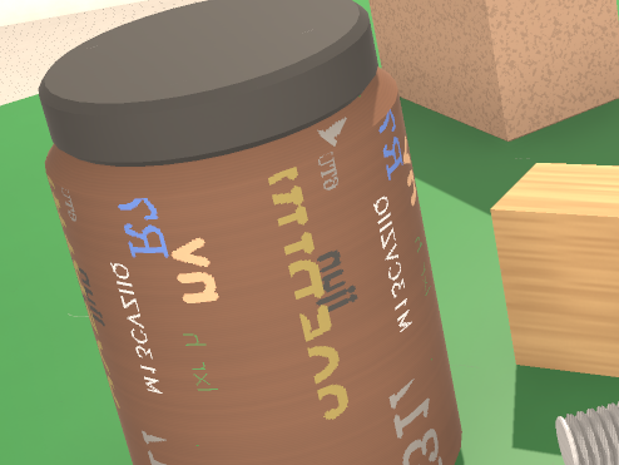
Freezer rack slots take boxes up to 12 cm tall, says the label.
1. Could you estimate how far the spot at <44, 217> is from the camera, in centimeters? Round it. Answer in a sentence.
The depth of the spot at <44, 217> is 61 cm.
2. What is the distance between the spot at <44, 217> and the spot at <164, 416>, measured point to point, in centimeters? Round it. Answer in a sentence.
The vector from the spot at <44, 217> to the spot at <164, 416> has a length of 27 cm.
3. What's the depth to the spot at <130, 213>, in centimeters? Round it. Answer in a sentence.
The camera sees the spot at <130, 213> at a depth of 32 cm.
